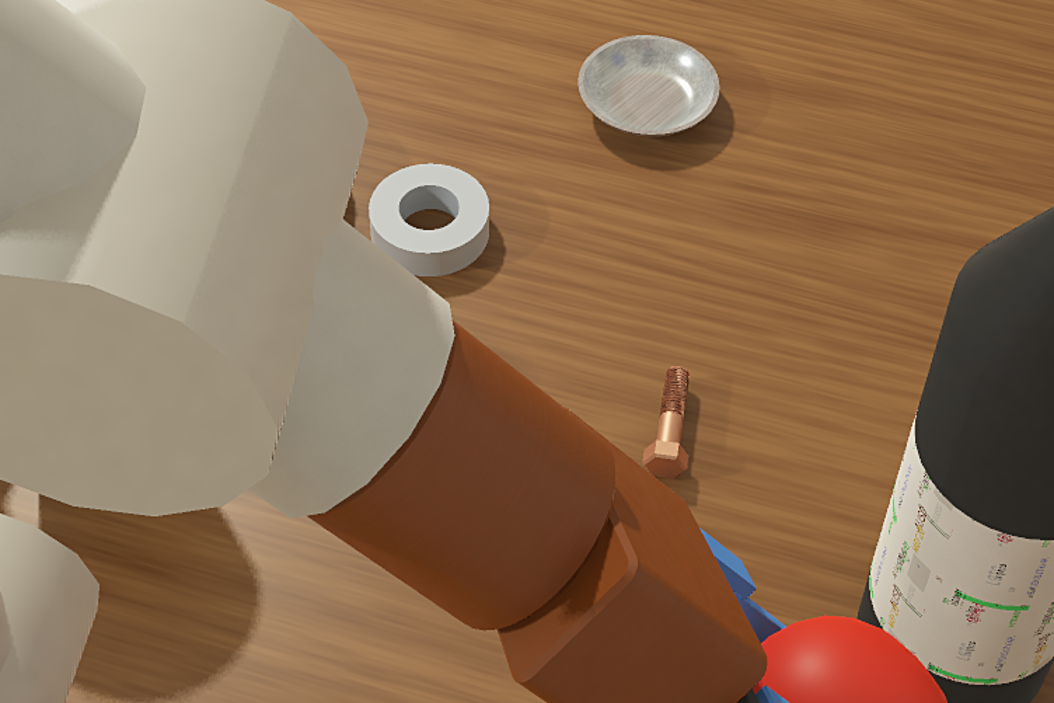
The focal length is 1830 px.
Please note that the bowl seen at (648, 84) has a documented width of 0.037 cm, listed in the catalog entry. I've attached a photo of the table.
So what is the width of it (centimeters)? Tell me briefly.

I think there's been a mix-up: it looks like 7.9 cm, not 0.037 cm.

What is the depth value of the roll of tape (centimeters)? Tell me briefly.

Close to 98.2 cm.

